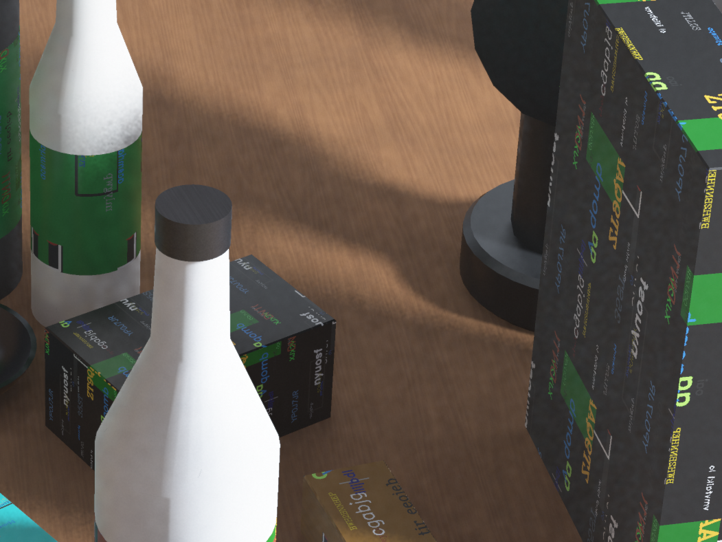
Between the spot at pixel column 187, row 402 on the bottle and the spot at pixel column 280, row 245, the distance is 525 millimetres.
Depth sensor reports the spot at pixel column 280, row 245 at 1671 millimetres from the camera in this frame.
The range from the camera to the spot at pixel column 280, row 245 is 1671 millimetres.
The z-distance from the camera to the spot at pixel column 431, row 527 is 1455 millimetres.
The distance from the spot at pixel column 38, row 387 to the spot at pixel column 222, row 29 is 422 millimetres.
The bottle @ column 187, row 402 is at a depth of 1151 millimetres.
